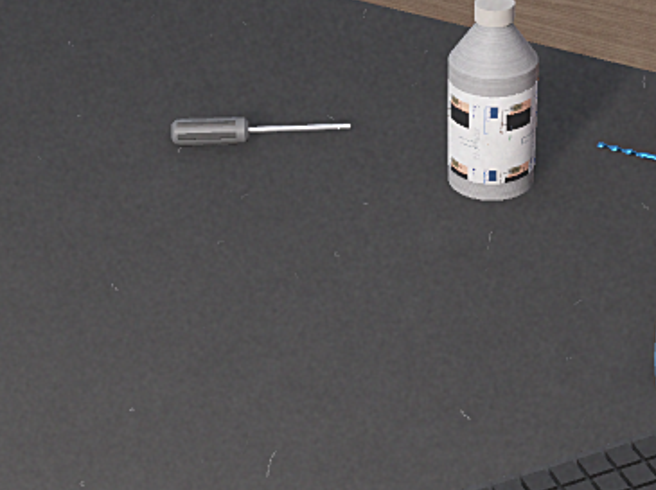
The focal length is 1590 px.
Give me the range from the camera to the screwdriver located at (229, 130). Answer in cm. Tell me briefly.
It's roughly 130 centimeters from the lens.
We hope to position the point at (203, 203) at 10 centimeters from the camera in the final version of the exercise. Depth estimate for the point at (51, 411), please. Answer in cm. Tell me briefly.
The point at (51, 411) sits about 104 centimeters away.
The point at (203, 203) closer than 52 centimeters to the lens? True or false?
False
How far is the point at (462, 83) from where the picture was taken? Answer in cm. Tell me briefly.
It's roughly 118 centimeters from the lens.
